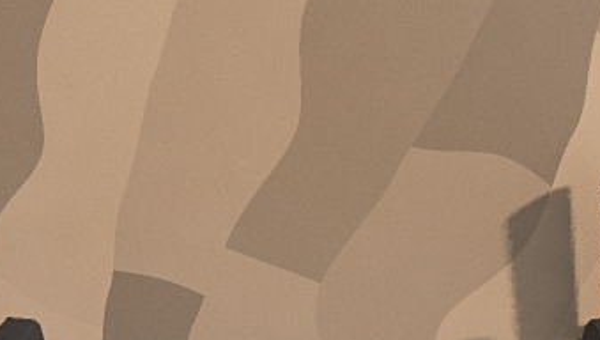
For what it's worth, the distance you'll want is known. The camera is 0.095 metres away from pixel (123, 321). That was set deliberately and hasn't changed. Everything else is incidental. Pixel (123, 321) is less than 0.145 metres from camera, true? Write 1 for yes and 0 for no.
1

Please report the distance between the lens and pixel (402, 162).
around 0.084 metres

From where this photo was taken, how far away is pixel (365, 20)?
around 0.077 metres

